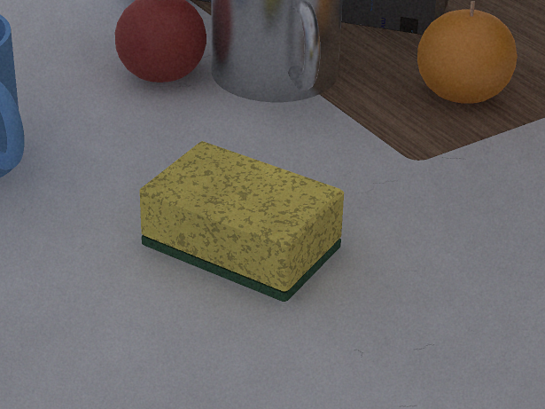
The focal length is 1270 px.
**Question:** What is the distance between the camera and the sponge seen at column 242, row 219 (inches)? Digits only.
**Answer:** 26.7

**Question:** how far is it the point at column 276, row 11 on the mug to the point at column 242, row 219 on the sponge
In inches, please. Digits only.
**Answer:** 7.7

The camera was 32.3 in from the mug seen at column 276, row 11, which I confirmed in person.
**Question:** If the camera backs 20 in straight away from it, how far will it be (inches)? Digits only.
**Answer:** 52.3

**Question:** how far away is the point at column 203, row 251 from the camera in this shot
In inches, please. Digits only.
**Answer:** 27.4

